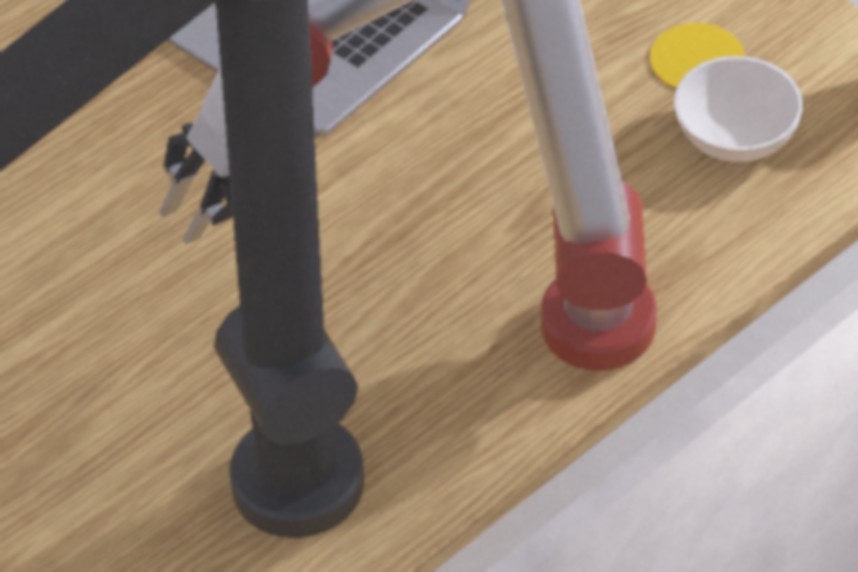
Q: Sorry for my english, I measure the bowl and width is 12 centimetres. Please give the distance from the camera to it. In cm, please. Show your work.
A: Actual size = 12.0 cm (from the question)
Edge pixels: (677, 109), (800, 109)
Apparent size = 800 − 677 = 123 px
Focal length ≈ 3100 px
Distance = focal length × actual size / apparent size = 3100 × 12.0 / 123 = 302.4 cm
